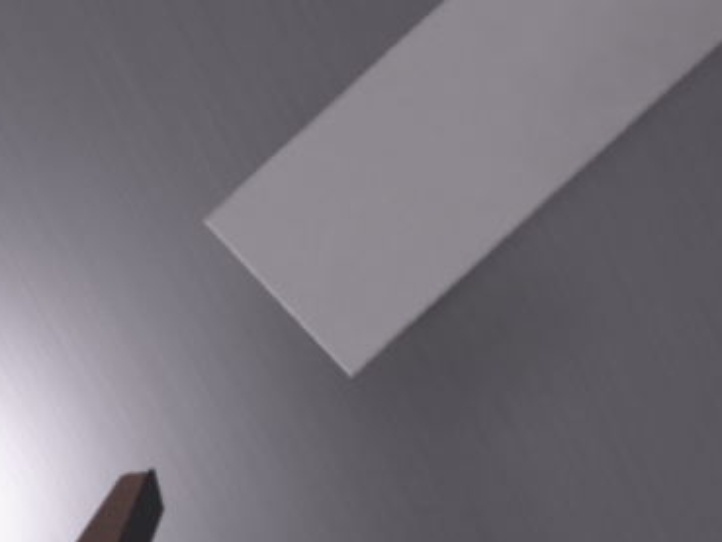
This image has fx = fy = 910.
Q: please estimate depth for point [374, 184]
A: 7.8 inches
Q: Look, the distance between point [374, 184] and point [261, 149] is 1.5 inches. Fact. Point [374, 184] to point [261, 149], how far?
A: 1.5 inches
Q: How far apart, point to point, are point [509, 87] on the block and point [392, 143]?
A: 1.1 inches
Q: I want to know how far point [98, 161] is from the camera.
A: 8.9 inches
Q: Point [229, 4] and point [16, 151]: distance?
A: 2.4 inches
